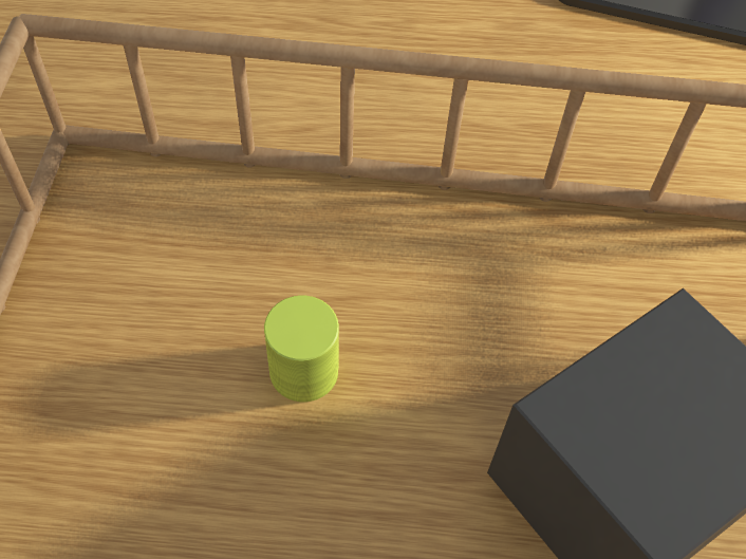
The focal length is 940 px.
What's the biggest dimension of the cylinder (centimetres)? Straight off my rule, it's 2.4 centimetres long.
2.4 cm.
